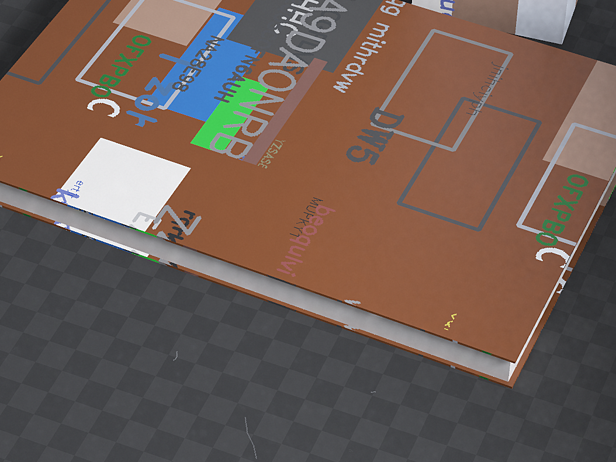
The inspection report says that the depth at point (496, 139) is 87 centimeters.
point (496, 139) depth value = 87 centimeters
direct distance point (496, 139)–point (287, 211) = 10 centimeters
